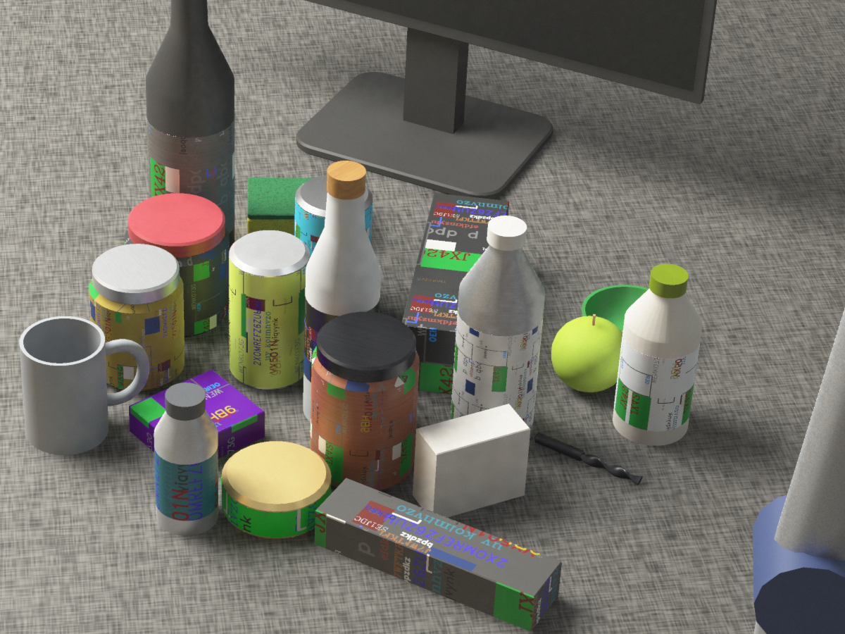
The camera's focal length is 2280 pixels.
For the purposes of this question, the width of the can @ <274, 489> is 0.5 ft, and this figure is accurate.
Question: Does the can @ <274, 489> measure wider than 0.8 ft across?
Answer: nope

